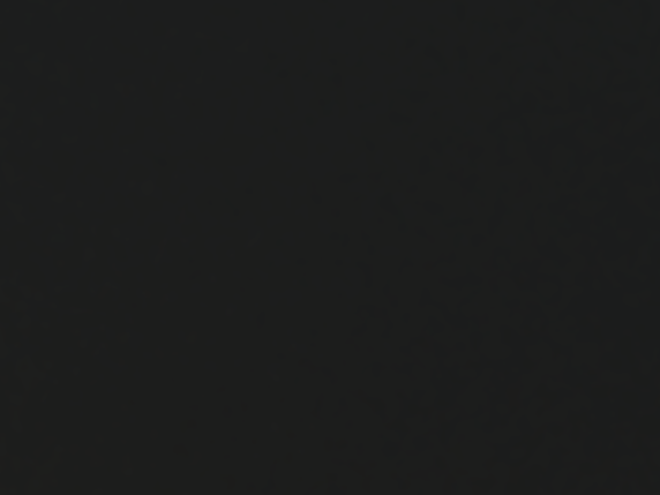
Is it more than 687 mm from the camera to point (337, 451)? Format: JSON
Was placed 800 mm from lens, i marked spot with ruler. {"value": true}
